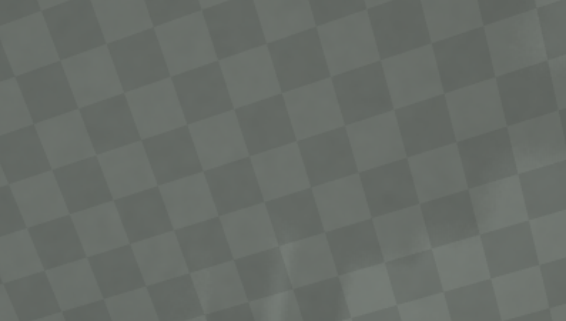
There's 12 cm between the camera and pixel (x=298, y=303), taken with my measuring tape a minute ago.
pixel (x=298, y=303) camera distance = 12 cm
